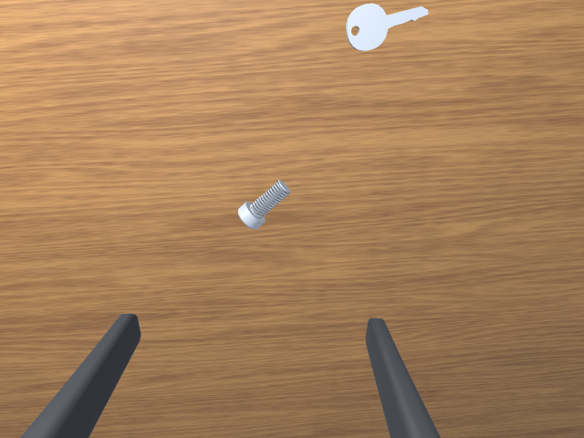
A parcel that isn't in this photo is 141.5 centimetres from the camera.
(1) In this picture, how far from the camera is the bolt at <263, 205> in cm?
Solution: about 18.3 centimetres
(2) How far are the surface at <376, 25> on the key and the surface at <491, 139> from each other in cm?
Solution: about 8.9 centimetres
